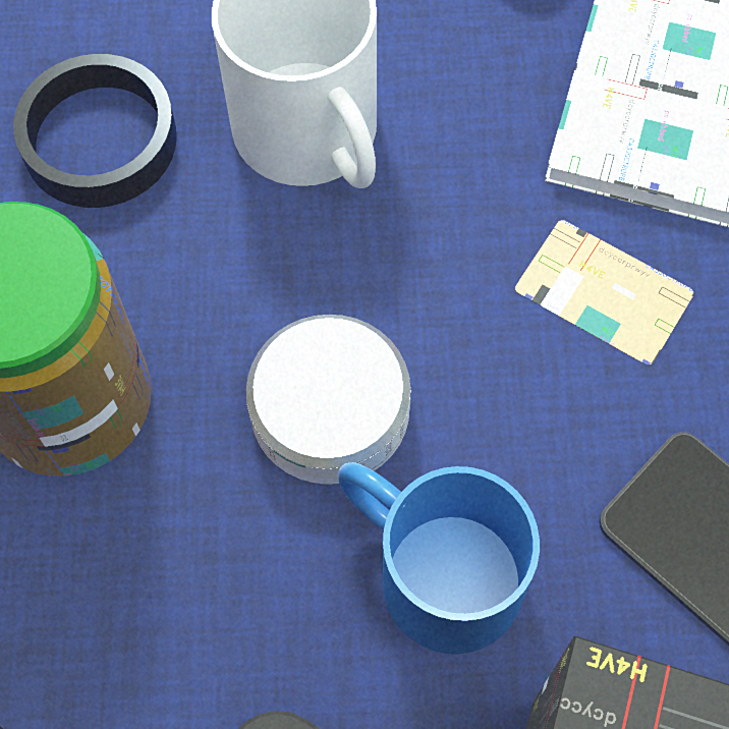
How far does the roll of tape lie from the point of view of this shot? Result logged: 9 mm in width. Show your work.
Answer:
9 mm can't be right, so I'll go by the picture.
True span ~ 9.0 cm
Edges: (19, 151), (171, 110)
Span in pixels = sqrt((171 - 19)**2 + (151 - 110)**2) = 157 px
Focal length ~ 1360 px
Depth = focal length * true span / span in pixels = 1360 * 9.0 / 157 = 78.0 cm
